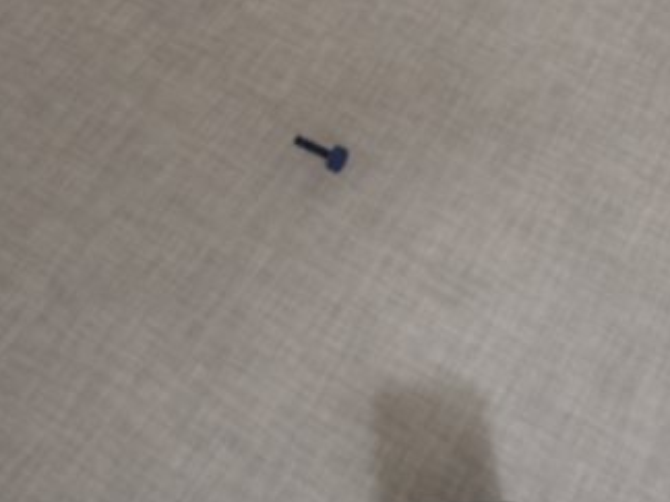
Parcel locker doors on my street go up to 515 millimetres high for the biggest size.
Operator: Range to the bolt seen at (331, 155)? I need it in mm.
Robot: ~266 millimetres.
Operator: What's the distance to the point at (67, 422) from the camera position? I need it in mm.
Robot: ~254 millimetres.
